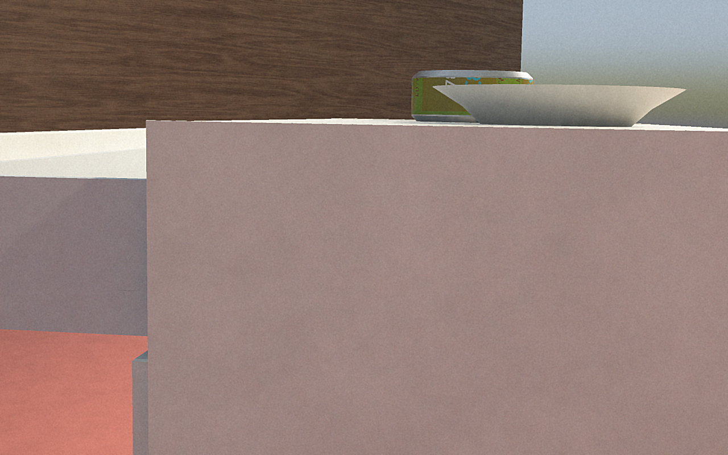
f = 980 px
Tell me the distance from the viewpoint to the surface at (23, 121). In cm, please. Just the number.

373.5

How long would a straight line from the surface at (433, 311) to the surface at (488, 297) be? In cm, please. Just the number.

2.3

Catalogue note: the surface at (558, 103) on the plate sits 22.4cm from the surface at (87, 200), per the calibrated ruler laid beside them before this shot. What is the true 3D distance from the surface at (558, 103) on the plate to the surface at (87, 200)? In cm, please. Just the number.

22.4

